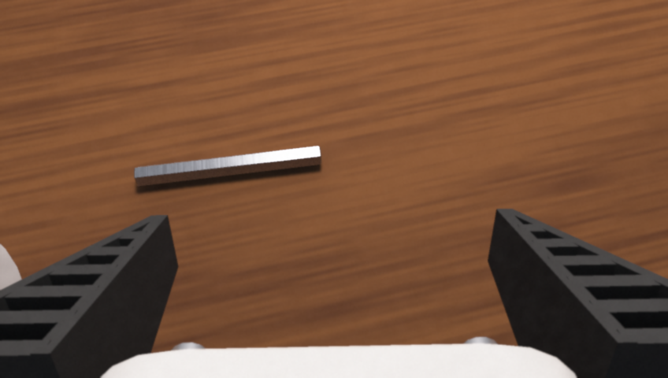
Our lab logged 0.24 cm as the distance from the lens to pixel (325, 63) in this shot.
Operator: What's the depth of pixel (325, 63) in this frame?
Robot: That 0.24 cm doesn't fit this picture. I'd estimate 22 cm.
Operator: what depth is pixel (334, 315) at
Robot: 17.7 cm.
